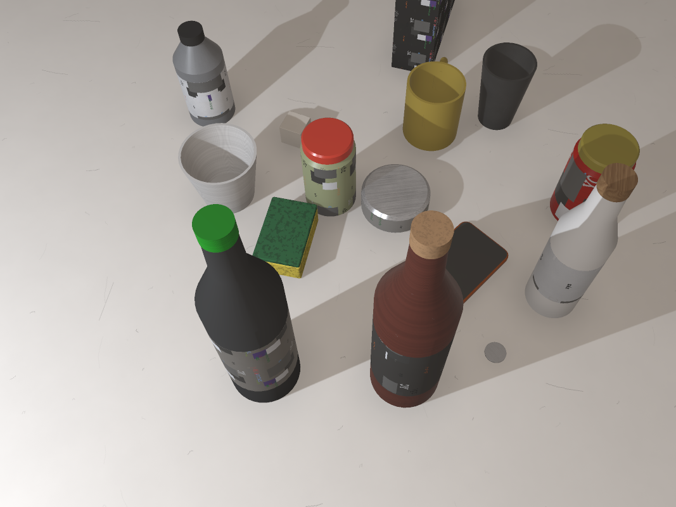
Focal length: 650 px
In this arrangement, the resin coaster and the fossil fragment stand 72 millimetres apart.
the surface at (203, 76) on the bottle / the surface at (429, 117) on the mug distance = 287 millimetres
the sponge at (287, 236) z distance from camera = 760 millimetres
